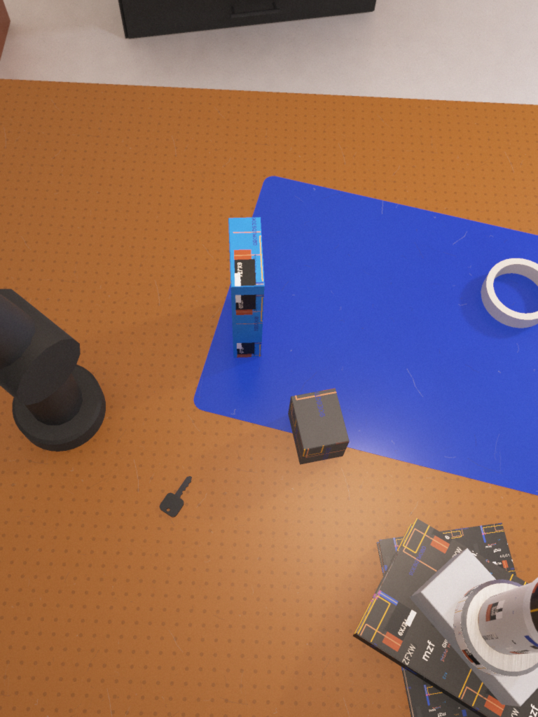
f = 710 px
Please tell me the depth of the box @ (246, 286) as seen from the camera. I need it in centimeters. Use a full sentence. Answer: The depth of the box @ (246, 286) is 74.6 centimetres.
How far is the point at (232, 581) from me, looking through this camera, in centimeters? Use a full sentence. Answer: The distance between the lens and the point at (232, 581) is 79.7 centimetres.
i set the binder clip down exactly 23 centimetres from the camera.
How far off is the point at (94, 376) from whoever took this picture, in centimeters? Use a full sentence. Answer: The camera depth at the point at (94, 376) is 89.5 centimetres.
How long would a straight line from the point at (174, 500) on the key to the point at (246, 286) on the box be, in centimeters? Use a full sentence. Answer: Measured in 3D, the distance from the point at (174, 500) on the key to the point at (246, 286) on the box is 27.2 centimetres.
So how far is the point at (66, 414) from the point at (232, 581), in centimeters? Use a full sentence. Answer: Measured in 3D, the distance from the point at (66, 414) to the point at (232, 581) is 26.9 centimetres.
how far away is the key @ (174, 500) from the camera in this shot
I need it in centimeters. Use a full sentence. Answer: The z-distance from the camera to the key @ (174, 500) is 83 centimetres.
